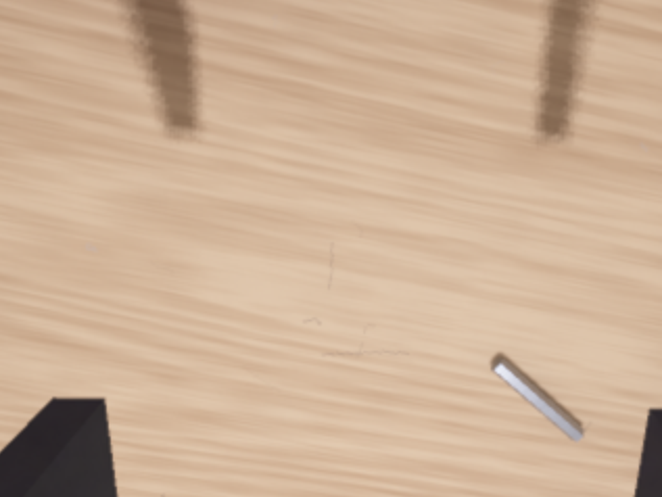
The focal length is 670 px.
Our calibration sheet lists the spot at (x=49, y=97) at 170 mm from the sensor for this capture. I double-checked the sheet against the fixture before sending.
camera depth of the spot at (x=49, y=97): 170 mm
